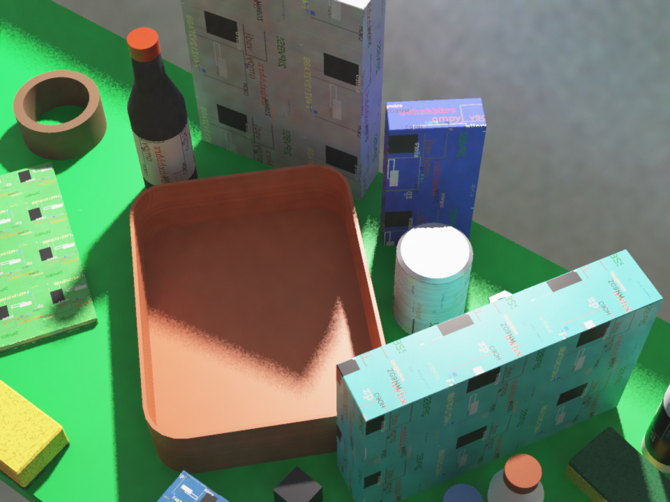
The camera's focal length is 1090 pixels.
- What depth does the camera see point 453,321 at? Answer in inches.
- 35.6 in
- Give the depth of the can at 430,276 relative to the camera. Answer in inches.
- 40.7 in
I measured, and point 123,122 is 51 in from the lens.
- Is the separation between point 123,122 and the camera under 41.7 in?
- no
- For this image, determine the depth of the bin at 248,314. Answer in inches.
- 44.6 in
